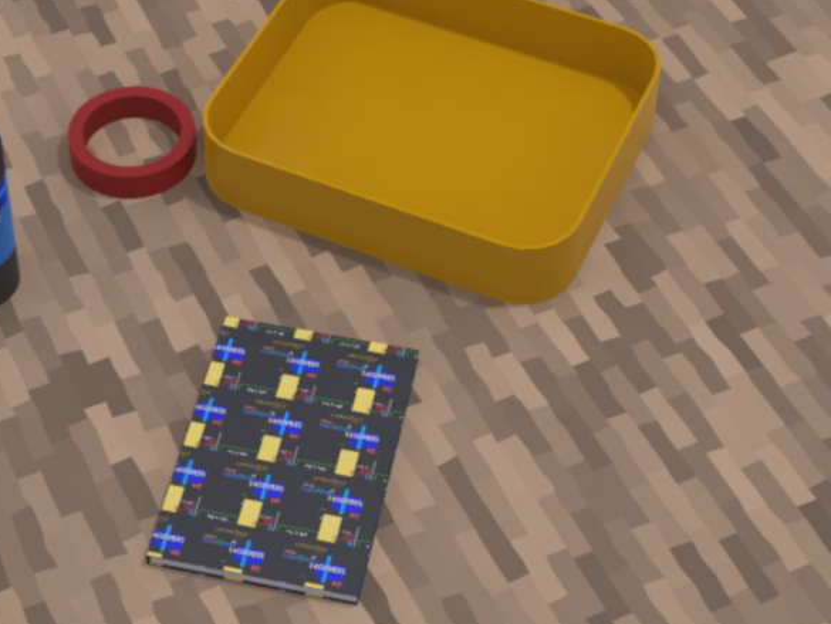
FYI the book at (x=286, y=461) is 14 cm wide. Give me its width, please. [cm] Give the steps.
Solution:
Actual size = 14.0 cm, as given
Answer: 14.0 cm
